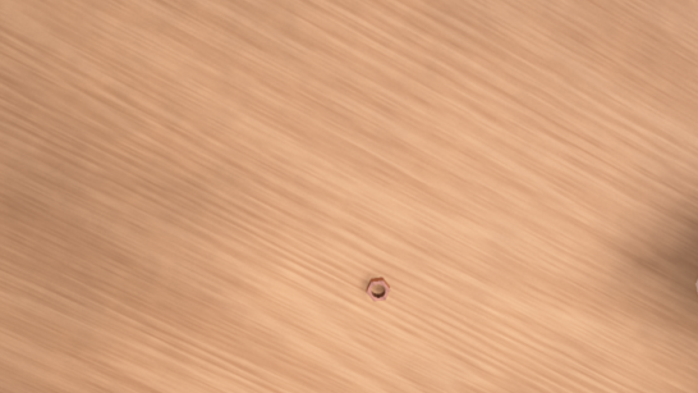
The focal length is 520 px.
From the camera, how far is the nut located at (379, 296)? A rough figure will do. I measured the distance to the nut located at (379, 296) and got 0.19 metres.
0.19 metres

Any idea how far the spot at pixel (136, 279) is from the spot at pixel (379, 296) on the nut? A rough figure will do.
approximately 0.09 metres

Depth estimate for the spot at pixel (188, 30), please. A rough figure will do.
approximately 0.18 metres

